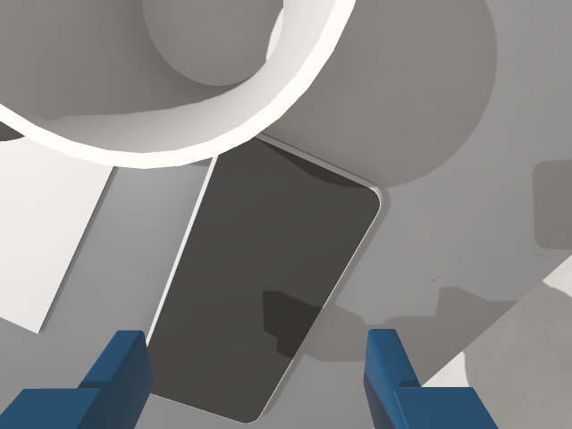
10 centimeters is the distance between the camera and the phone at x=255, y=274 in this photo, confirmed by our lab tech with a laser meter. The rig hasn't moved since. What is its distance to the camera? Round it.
10 centimeters
